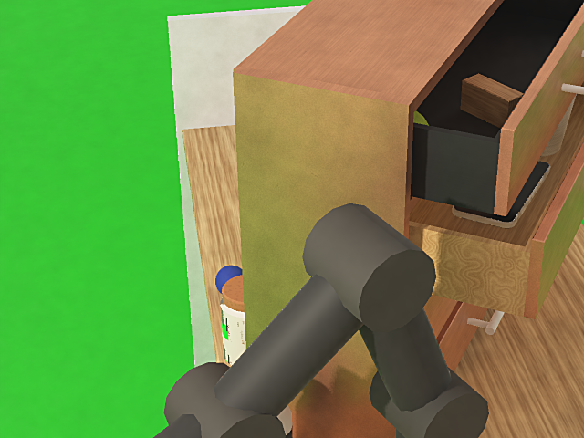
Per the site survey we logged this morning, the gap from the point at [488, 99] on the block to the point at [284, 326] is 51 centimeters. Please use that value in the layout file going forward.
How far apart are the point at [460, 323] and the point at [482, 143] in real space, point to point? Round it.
About 51 centimeters
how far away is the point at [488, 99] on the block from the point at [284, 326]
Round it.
51 centimeters
